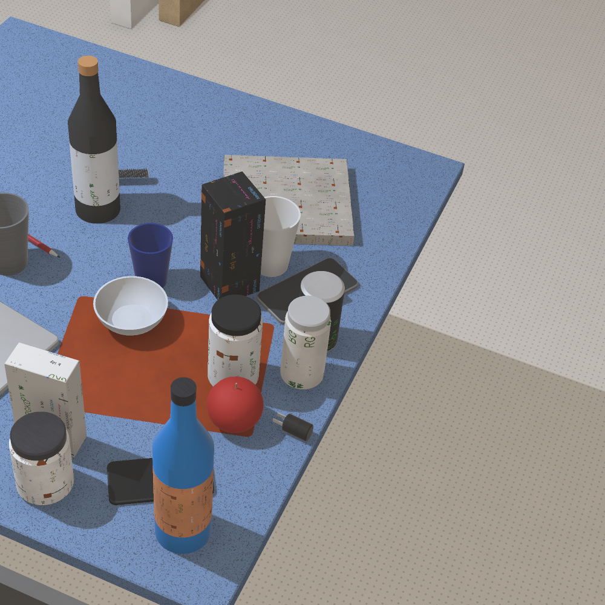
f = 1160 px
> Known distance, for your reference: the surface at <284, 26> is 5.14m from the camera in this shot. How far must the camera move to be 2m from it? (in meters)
3.14m.
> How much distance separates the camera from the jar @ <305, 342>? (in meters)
2.12m.
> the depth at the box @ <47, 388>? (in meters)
1.95m.
